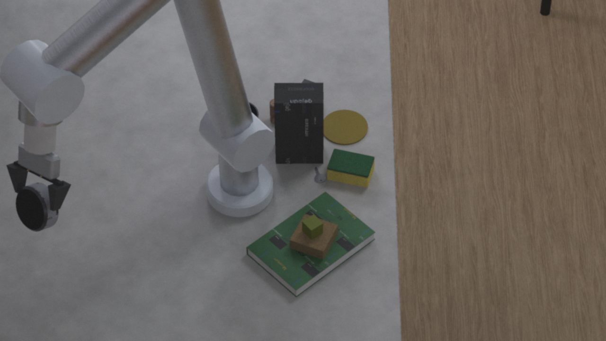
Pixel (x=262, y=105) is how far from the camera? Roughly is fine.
3.6 metres
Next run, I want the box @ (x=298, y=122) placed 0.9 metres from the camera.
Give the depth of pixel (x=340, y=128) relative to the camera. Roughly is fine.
3.6 metres
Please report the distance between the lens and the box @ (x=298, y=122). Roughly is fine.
3.4 metres
